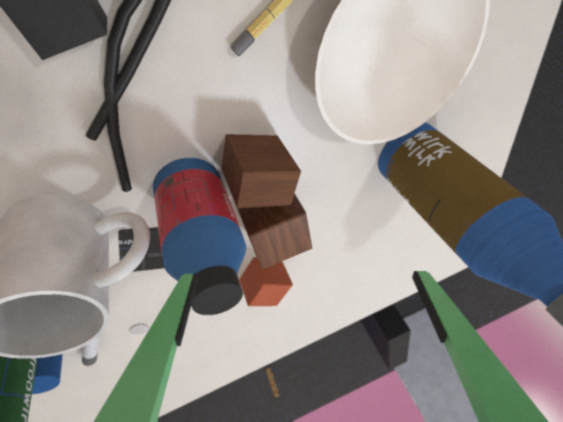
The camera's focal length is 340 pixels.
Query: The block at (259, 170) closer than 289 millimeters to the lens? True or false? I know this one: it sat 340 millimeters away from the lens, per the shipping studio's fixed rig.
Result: False
